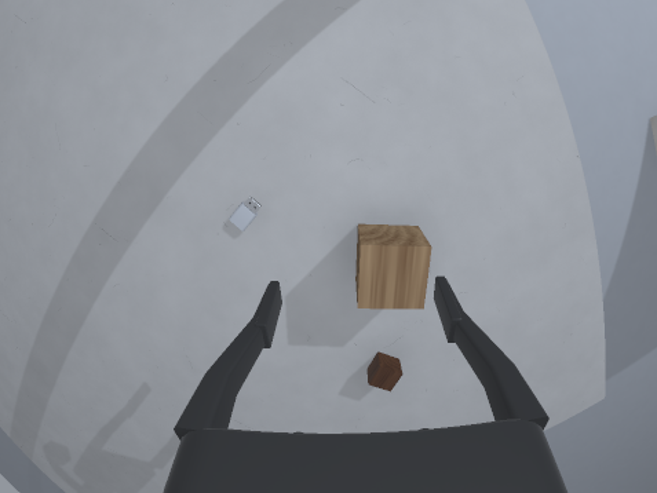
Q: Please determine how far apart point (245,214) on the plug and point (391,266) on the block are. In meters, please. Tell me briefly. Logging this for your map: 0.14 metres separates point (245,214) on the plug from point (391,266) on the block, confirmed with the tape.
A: I get 0.14 meters.
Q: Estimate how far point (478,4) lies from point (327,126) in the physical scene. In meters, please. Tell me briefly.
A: I get 0.182 meters.
